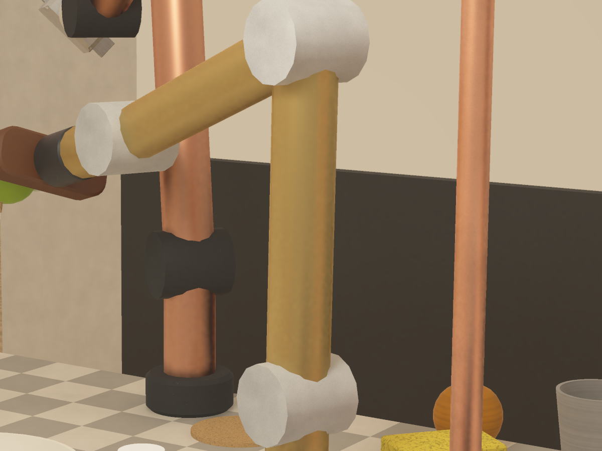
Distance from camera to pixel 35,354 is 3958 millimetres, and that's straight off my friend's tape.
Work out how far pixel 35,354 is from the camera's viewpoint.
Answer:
3958 millimetres.
